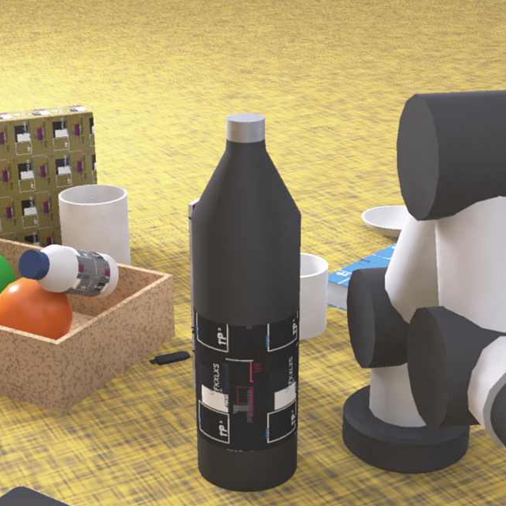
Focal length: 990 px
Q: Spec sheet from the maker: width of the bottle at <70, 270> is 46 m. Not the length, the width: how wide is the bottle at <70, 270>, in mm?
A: It looks closer to 46 mm, so I'd double-check that 46 m.
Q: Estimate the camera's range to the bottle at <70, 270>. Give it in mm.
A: 1022 mm
